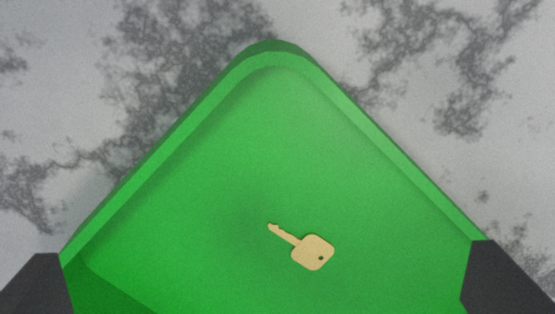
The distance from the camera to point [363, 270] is 31.5 centimetres.
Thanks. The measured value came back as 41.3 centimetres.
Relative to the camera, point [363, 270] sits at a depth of 41.3 centimetres.
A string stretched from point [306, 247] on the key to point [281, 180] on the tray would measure 7.5 centimetres.
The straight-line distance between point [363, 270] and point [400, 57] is 21.2 centimetres.
